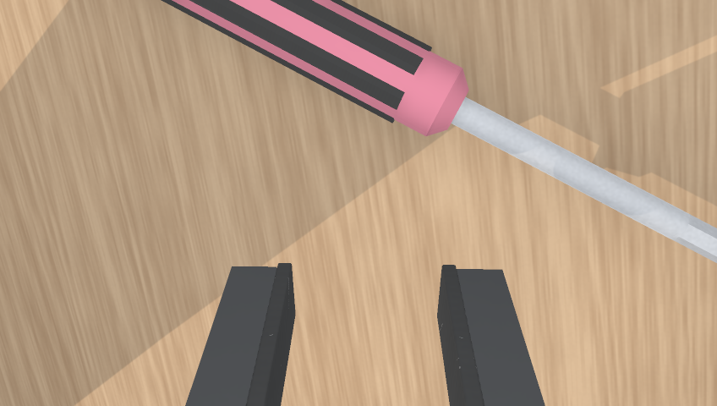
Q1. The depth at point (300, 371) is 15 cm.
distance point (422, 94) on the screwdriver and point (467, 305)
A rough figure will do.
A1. I get 4 cm.

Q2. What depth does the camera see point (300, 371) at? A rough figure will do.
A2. Depth: 15 cm.

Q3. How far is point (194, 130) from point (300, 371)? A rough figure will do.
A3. I get 7 cm.

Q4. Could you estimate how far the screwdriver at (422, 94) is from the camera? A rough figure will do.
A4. Depth: 11 cm.

